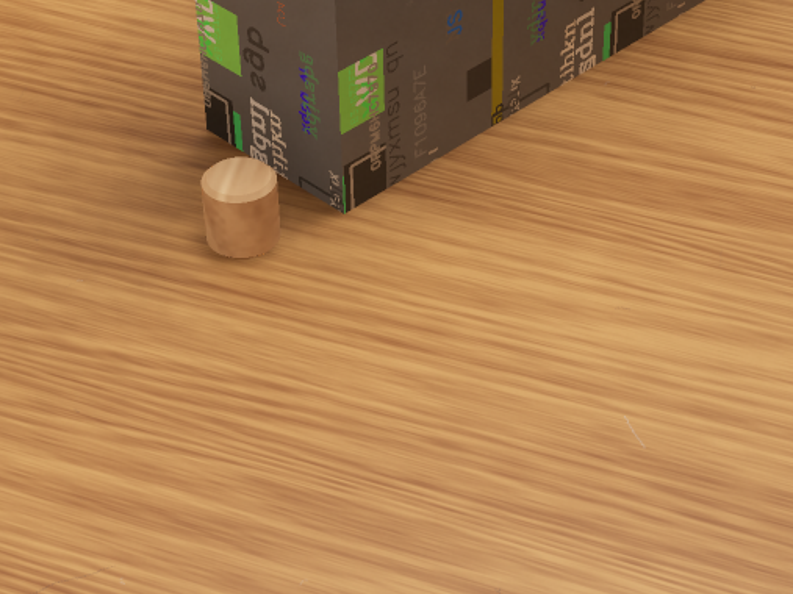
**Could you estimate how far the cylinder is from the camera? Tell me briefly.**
Its depth is about 21.9 in.

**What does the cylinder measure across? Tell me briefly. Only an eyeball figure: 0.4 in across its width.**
Something like 0.8 in.

